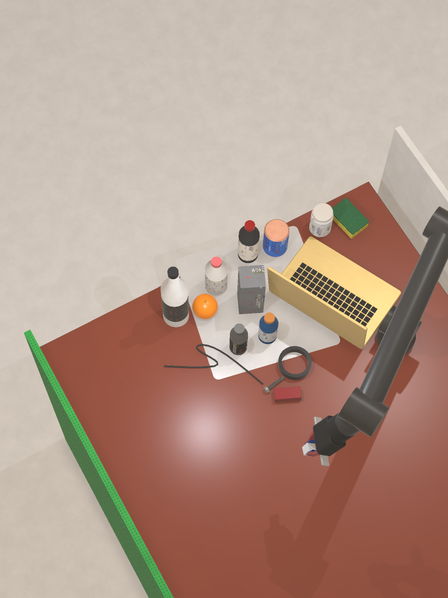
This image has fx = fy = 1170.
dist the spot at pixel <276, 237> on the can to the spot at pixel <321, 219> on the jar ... 0.15 m
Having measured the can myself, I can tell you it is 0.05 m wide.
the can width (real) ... 0.05 m
